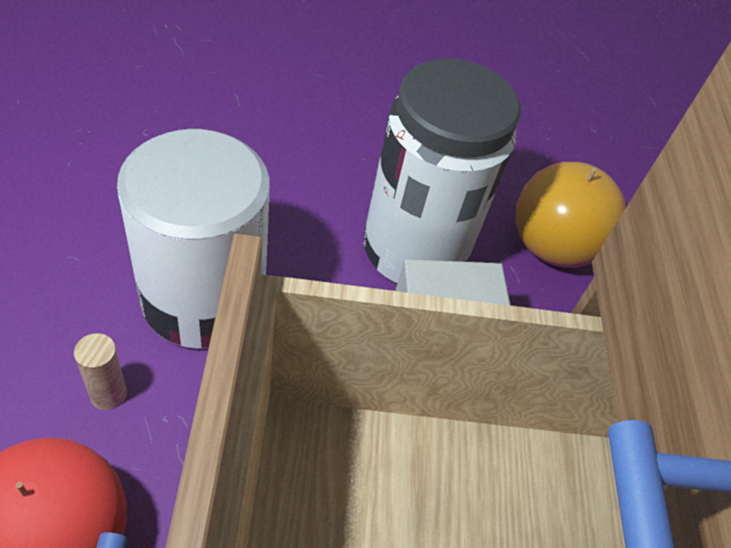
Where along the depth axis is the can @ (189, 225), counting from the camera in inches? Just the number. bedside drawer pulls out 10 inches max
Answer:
13.6
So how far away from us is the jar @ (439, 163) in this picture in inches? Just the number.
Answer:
15.1
